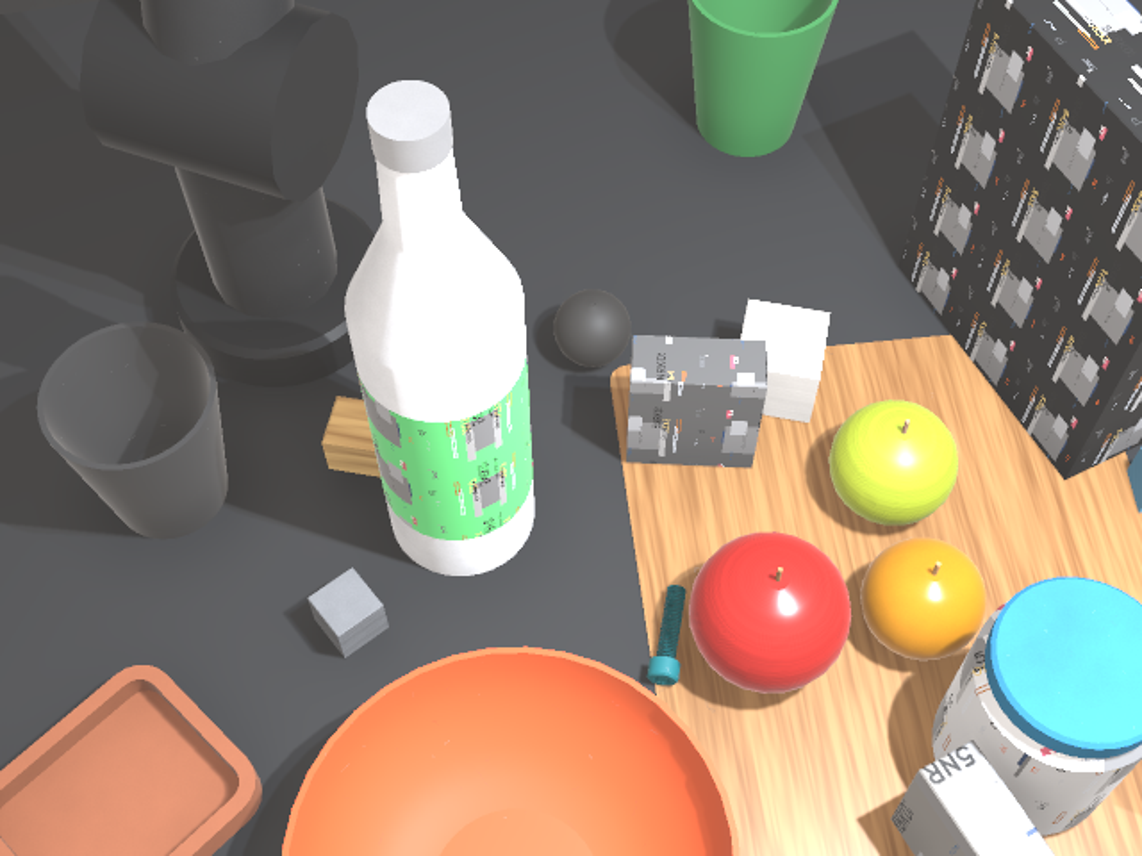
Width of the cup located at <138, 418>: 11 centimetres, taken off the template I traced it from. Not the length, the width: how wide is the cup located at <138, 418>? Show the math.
Actual size = 11.0 cm (your figure)
Answer: 11.0 cm
